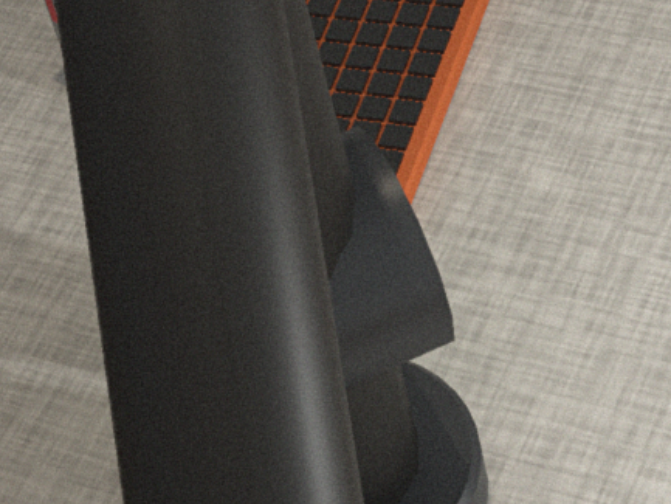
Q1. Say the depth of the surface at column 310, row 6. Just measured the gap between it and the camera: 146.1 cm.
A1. 146.1 cm.

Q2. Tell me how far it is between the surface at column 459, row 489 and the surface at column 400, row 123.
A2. 26.8 cm.

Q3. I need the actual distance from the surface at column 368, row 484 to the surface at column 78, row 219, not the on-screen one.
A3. 30.9 cm.

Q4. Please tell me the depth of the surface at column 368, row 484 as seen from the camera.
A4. 117.5 cm.

